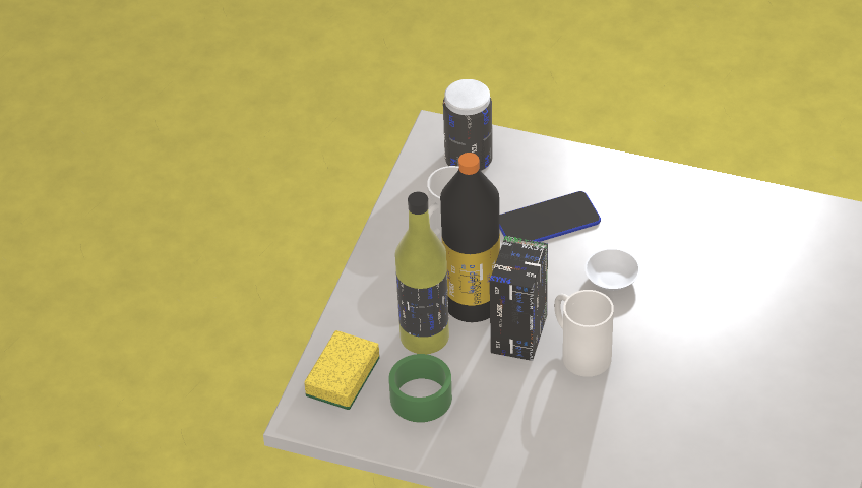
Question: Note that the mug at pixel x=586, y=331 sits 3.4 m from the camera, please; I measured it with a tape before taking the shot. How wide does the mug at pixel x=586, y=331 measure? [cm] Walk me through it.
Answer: Distance ≈ 340.0 cm, as given
Endpoints: (563, 337), (612, 328)
Apparent size = √((612 - 563)² + (337 - 328)²) = 50 px
Focal length ≈ 2310 px
Actual size = distance × apparent size / focal length = 340.0 × 50 / 2310 = 7.4 cm
